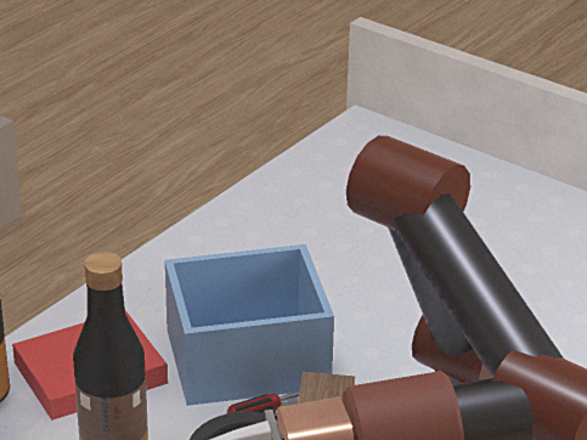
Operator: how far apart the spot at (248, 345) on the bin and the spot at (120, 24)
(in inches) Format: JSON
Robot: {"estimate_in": 105.7}
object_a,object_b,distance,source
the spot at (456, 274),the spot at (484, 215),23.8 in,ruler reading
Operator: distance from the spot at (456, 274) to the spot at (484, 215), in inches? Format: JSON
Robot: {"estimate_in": 23.8}
